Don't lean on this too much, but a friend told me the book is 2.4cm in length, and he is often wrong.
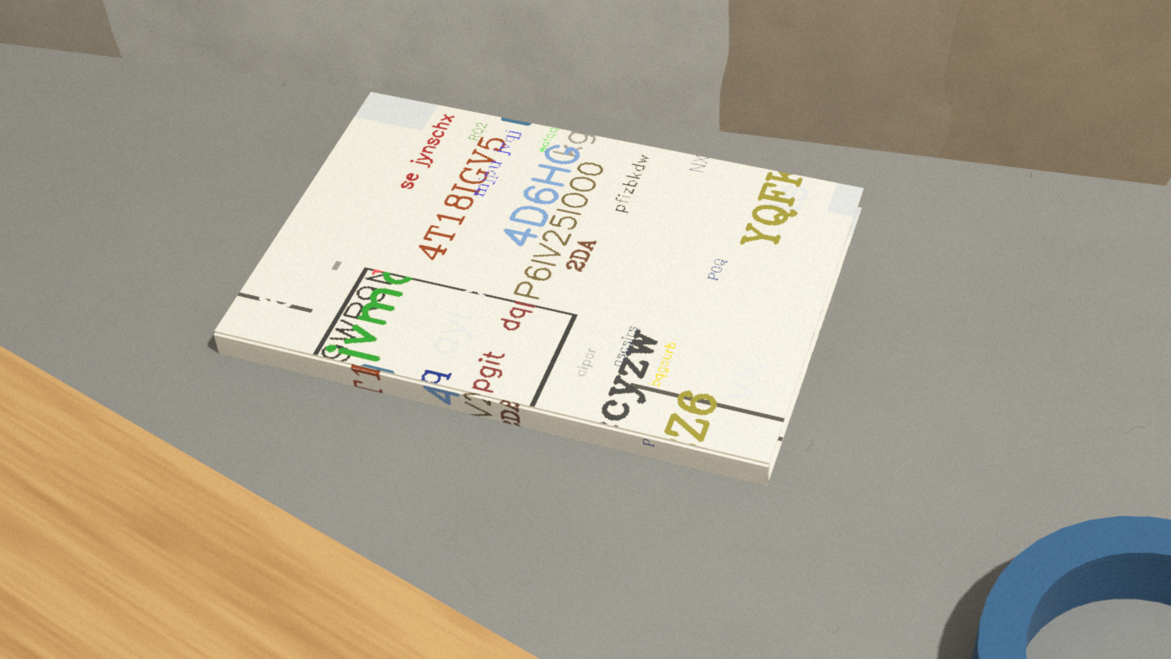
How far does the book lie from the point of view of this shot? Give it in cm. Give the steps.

Real size ≈ 20.0 cm
Opposite edges: (293, 211), (817, 337)
Size in pixels = √((817 − 293)² + (337 − 211)²) = 539 px
Focal length ≈ 1750 px
Depth = focal length × real size ÷ size in pixels = 1750 × 20.0 ÷ 539 = 64.9 cm
